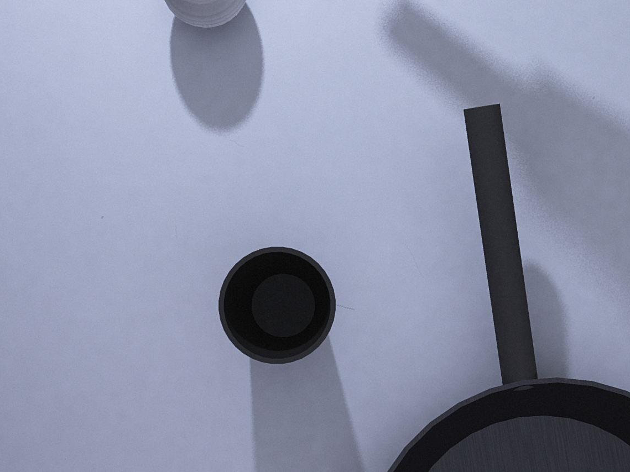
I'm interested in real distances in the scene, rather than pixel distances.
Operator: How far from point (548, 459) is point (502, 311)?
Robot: 112 mm or so.
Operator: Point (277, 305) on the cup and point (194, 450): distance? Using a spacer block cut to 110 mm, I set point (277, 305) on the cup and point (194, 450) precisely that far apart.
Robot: It's 110 mm, as stated.
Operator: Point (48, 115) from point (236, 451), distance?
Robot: Straight line: 258 mm.
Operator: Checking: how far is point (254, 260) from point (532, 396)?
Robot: Straight line: 197 mm.
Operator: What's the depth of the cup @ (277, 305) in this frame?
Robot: 681 mm.
